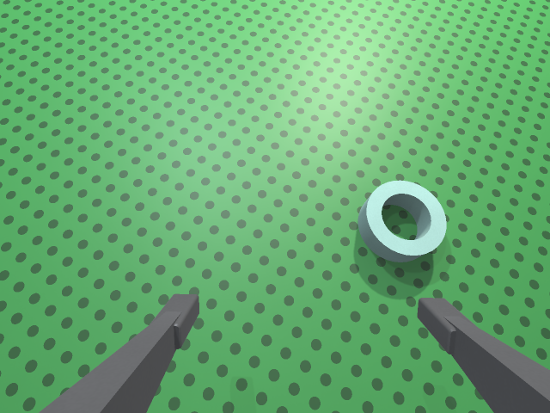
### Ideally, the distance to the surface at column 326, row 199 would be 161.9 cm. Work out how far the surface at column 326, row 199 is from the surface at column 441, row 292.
Approximately 9.6 cm

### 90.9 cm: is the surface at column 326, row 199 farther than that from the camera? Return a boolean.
False

